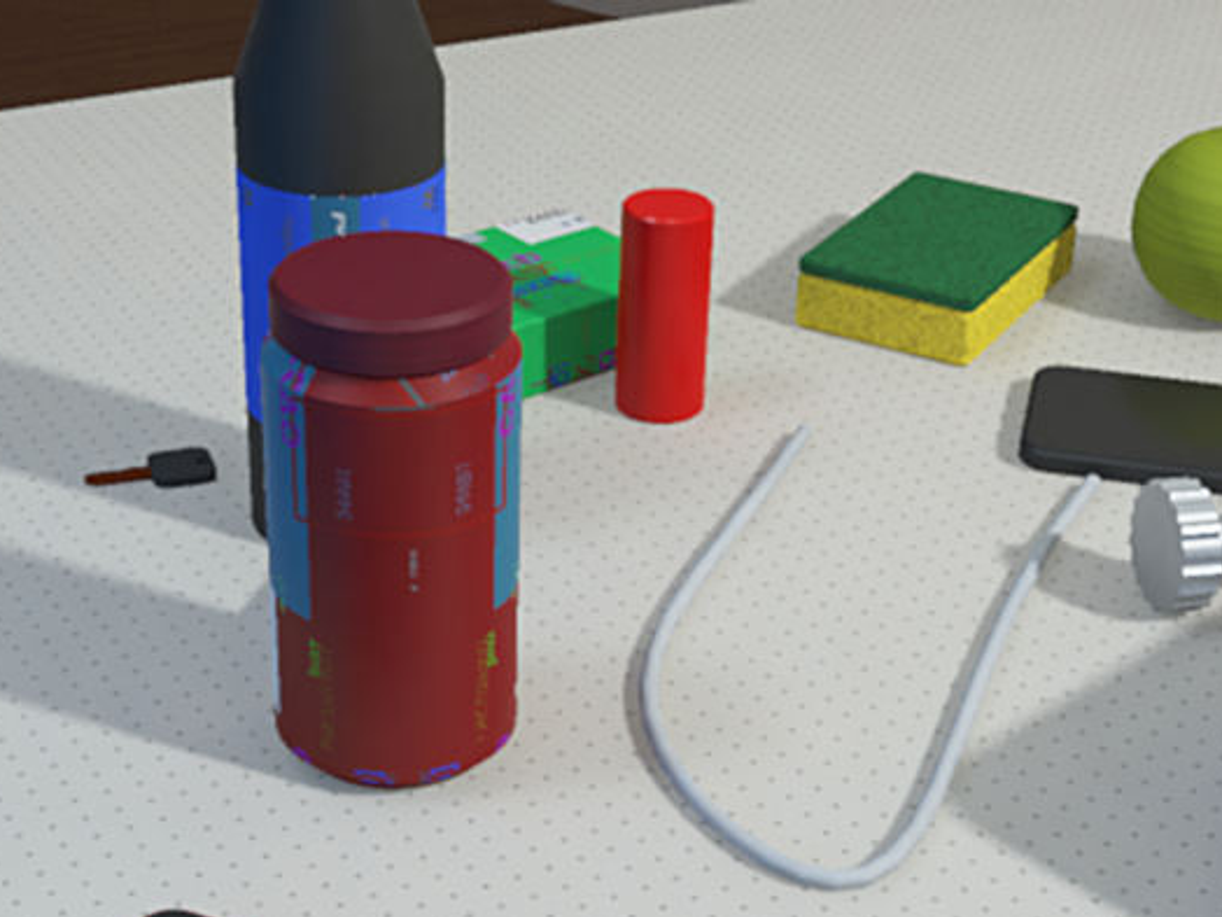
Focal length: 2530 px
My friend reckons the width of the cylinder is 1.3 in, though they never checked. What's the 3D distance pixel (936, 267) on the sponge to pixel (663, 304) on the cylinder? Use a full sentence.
Measured point to point, pixel (936, 267) on the sponge and pixel (663, 304) on the cylinder are 4.9 in apart.
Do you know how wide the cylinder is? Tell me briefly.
Measured across, the cylinder comes to 1.1 in.
